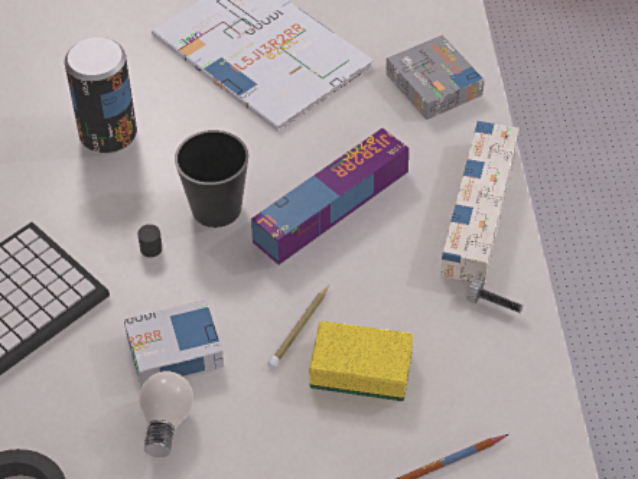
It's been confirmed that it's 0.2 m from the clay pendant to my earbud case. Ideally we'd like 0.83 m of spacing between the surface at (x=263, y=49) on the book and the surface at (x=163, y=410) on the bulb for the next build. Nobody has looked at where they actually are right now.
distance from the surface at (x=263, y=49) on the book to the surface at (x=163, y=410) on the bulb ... 0.53 m
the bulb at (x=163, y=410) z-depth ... 1.34 m
